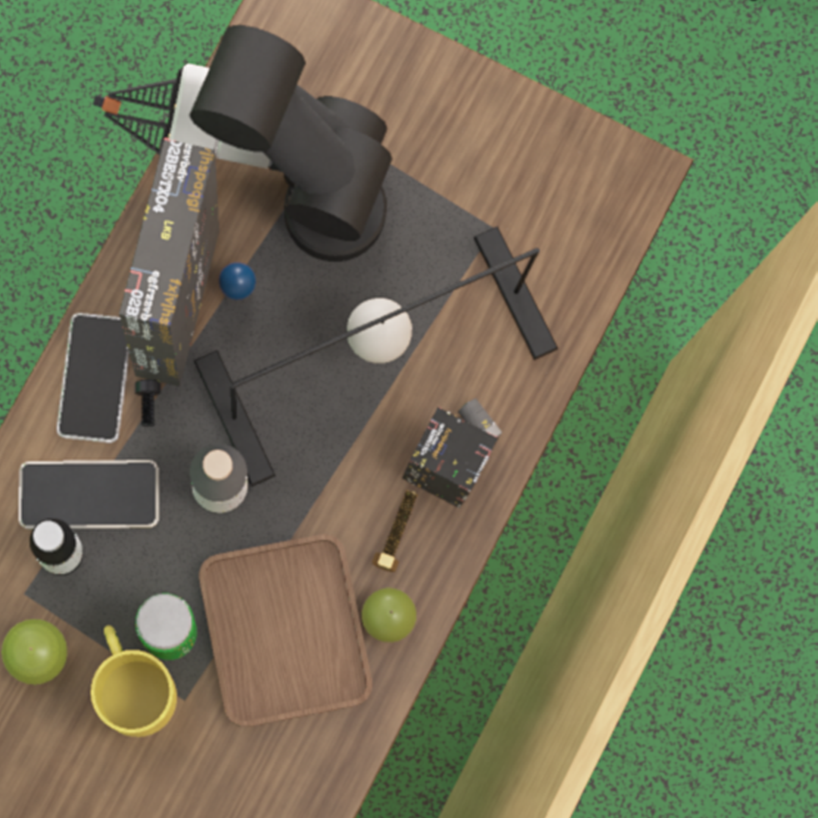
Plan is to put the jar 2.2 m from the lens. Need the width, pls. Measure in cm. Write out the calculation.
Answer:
Distance ~ 211.6 cm
Edge pixels: (140, 639), (192, 614)
Size in the image = sqrt((192 - 140)**2 + (639 - 614)**2) = 58 px
Focal length ~ 2010 px
Physical size = distance * size in the image / focal length = 211.6 * 58 / 2010 = 6.1 cm
